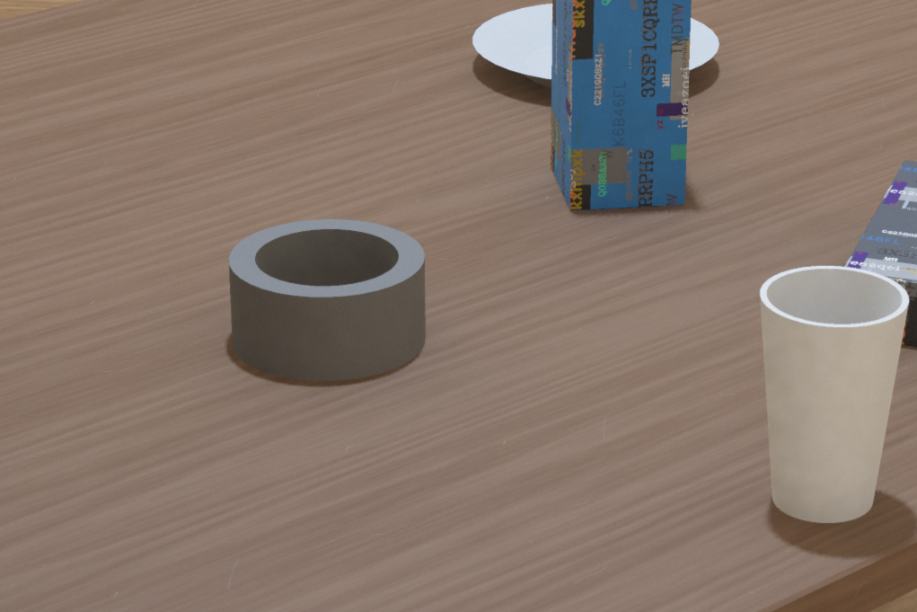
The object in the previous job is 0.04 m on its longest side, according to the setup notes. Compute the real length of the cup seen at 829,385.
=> Around 0.12 m long.
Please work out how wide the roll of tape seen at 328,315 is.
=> About 0.1 m.
